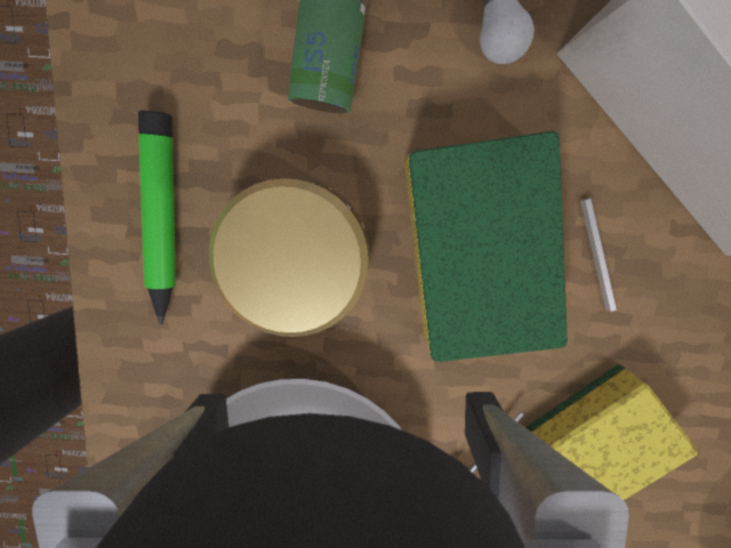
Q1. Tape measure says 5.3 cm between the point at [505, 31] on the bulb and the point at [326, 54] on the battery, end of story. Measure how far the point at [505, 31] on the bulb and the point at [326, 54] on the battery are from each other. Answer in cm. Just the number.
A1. 5.3

